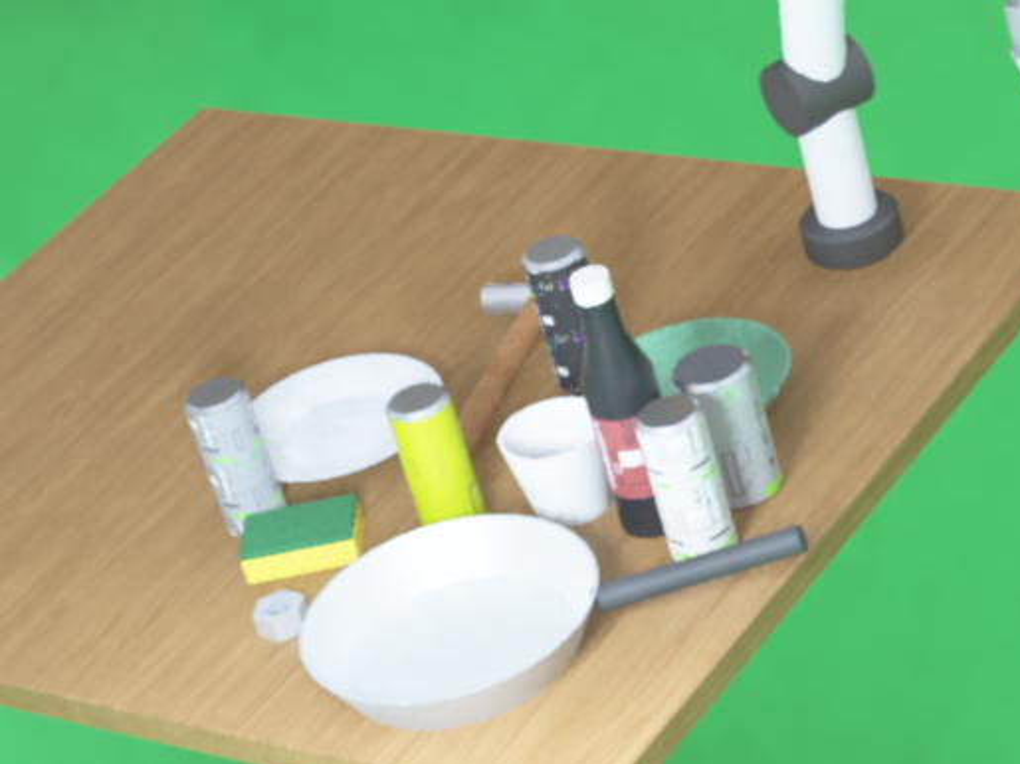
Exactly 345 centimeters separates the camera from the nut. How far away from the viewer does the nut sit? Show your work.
Depth ≈ 345.0 cm (your figure)
So the depth is 345.0 cm.
